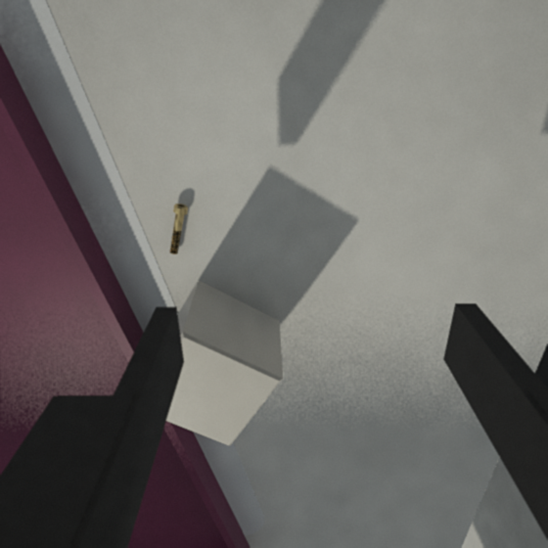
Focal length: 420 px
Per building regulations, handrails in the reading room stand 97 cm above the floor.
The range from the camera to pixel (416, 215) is 14.4 cm.
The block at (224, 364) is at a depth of 12.8 cm.
